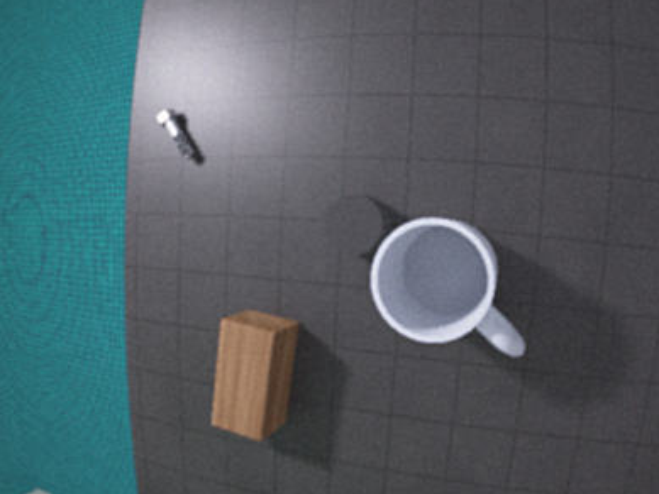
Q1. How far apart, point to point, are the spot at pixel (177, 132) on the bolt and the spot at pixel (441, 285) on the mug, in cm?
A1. That's roughly 24.9 centimeters.

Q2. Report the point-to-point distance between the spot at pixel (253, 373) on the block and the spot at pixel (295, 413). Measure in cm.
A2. Approximately 6.7 centimeters.

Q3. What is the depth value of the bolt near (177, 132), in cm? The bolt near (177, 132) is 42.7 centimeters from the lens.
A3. The depth is 42.7 centimeters.

